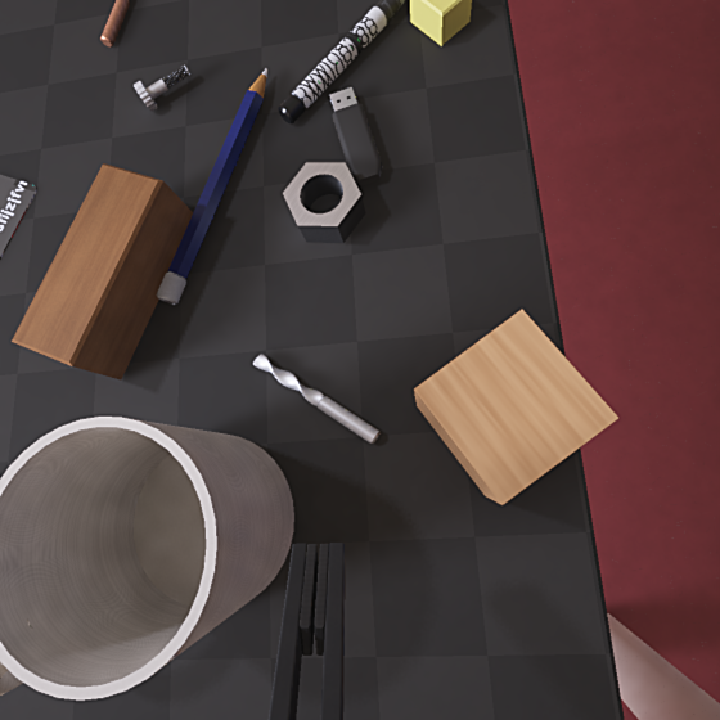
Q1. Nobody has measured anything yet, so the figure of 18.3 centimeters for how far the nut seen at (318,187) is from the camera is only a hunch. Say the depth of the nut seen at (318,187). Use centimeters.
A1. 22.8

